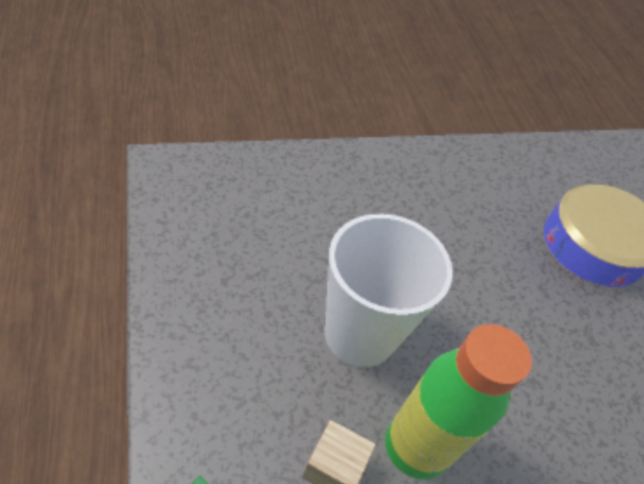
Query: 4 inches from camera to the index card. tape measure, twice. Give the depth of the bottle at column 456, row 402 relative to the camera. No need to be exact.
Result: 10 inches.
